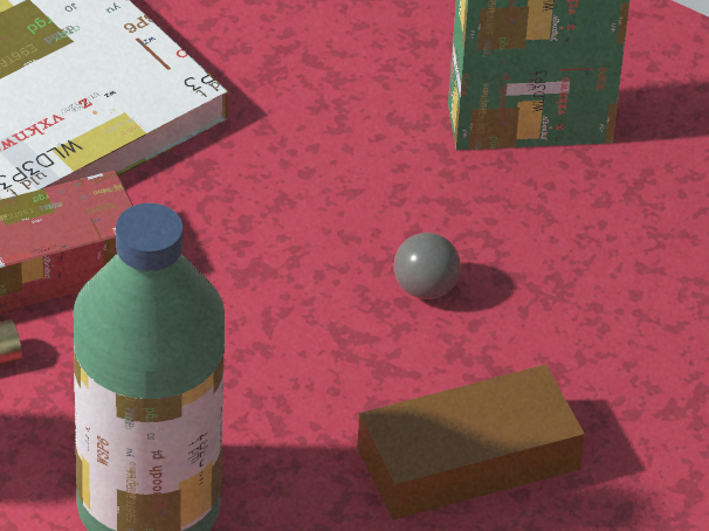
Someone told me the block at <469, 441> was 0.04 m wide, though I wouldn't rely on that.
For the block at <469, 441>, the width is 0.05 m.
